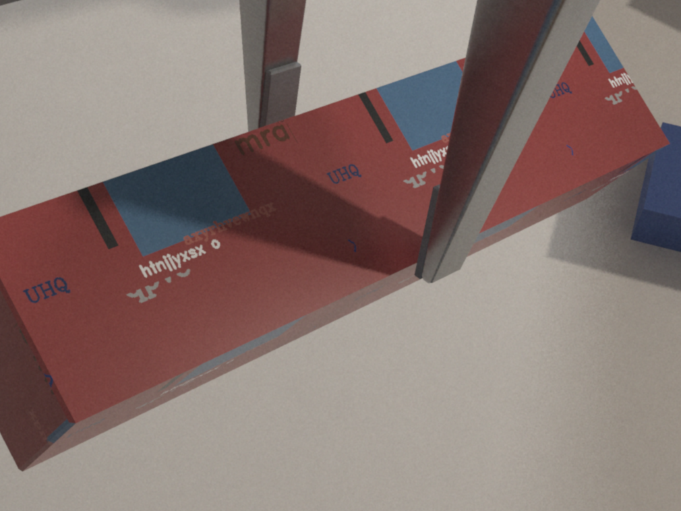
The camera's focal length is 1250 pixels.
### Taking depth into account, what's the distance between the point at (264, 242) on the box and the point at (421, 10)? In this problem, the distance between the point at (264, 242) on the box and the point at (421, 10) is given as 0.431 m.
0.431 m

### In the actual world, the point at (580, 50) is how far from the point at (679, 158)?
Approximately 0.253 m

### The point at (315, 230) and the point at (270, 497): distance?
Approximately 0.3 m

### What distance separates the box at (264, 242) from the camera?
Approximately 0.306 m

